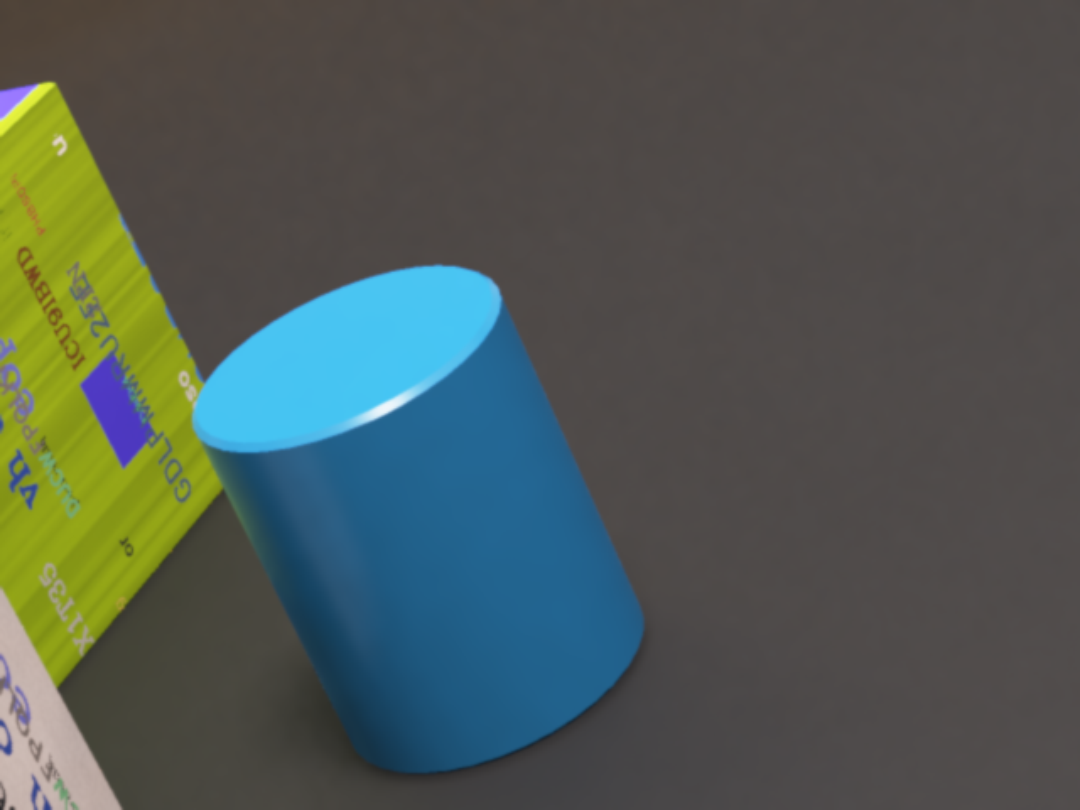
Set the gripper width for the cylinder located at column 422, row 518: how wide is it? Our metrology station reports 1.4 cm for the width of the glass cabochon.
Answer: roughly 6 cm
